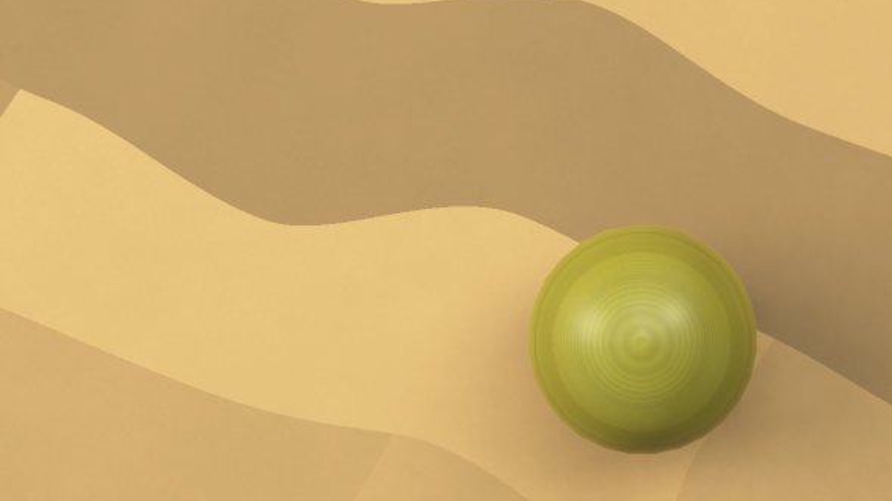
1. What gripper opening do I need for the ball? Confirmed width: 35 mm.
35 mm
